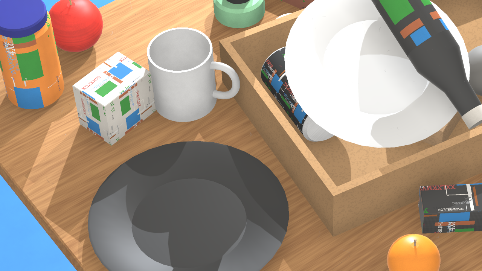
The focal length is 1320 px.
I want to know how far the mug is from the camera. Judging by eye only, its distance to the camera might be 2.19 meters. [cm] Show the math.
True size ≈ 9.6 cm
Endpoints: (153, 93), (213, 53)
Apparent size = √((213 - 153)² + (93 - 53)²) = 72 px
Depth = focal length × true size / apparent size = 1320 × 9.6 / 72 = 176.0 cm
